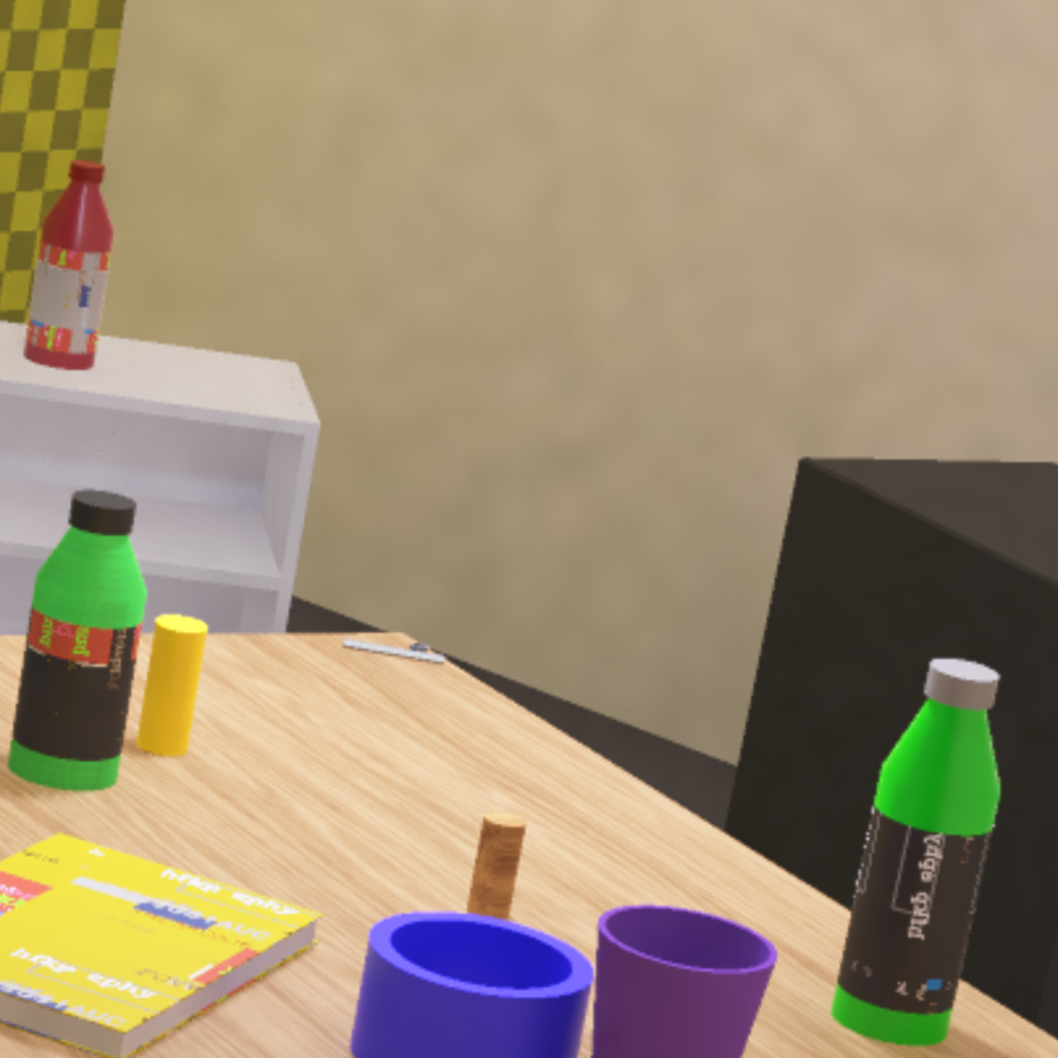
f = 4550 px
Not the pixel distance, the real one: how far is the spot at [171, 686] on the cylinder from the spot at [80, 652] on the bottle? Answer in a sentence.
They're about 0.09 metres apart.
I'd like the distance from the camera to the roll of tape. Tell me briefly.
Roughly 1.82 metres.
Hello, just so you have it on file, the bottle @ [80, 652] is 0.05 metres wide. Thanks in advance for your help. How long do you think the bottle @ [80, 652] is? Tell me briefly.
0.13 metres.
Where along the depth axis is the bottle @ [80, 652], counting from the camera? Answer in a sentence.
That's 2.01 metres.
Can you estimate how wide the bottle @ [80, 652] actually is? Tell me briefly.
0.05 metres wide.
